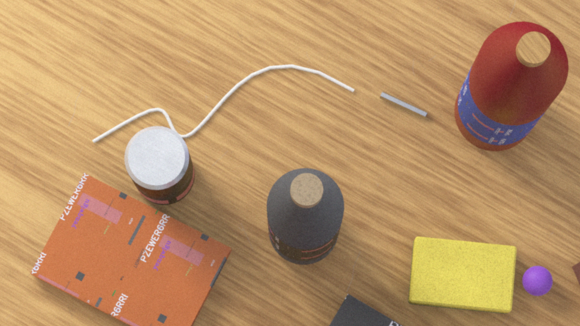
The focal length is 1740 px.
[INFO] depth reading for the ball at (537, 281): 1.85 m
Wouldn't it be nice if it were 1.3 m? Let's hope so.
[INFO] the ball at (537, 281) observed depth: 1.85 m
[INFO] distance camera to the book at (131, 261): 1.86 m
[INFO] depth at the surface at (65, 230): 1.86 m
